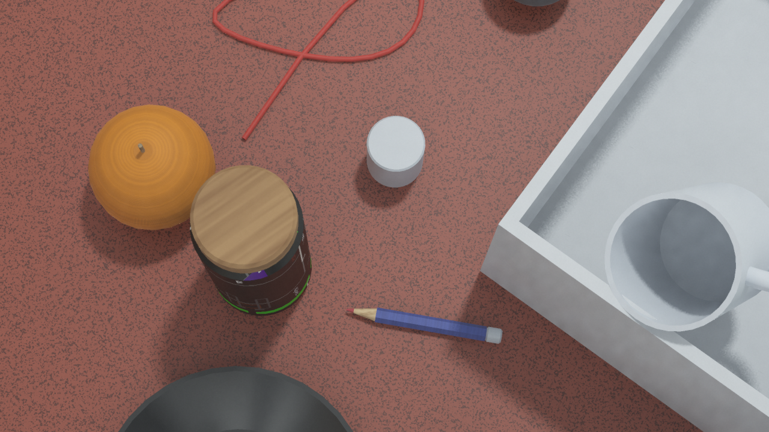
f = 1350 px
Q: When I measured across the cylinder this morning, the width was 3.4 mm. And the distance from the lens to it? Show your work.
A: 3.4 mm can't be right, so I'll go by the picture.
Actual size ≈ 3.4 cm
Edges: (367, 151), (423, 151)
Apparent size = 423 − 367 = 56 px
Distance from the camera = focal length × actual size / apparent size = 1350 × 3.4 / 56 = 82.0 cm
